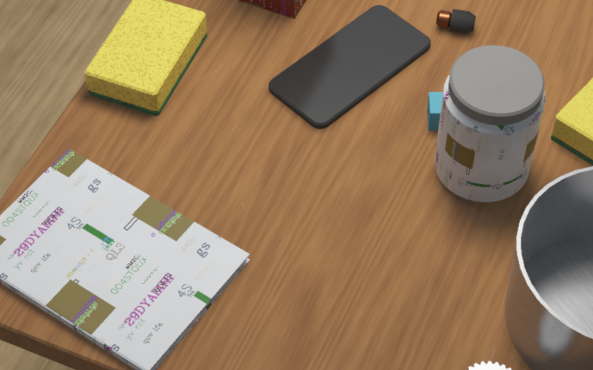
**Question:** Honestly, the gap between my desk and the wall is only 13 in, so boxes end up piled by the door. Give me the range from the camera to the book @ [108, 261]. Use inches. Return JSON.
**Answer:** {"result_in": 42.4}

